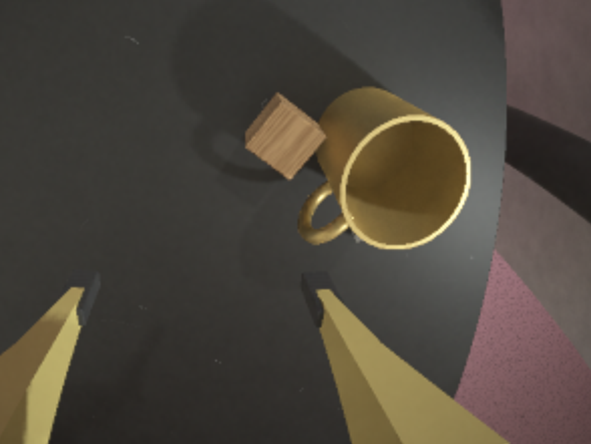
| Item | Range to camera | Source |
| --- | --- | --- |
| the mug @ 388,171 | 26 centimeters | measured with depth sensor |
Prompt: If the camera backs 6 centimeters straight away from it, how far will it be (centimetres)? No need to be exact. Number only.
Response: 32

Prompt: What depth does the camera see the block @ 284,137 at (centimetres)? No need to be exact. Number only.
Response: 21

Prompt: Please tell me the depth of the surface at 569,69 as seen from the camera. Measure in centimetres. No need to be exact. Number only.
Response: 45

